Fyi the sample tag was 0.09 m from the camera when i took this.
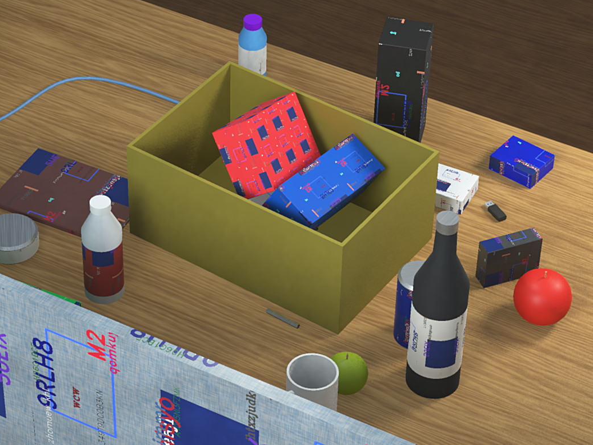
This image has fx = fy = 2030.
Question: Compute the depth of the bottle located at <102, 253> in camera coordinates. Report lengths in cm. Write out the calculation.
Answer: Physical size ≈ 5.7 cm
Edge pixels: (82, 250), (122, 248)
Size in pixels = sqrt((122 - 82)^2 + (250 - 248)^2) = 40 px
Depth = focal length * physical size / size in pixels = 2030 * 5.7 / 40 = 289.3 cm
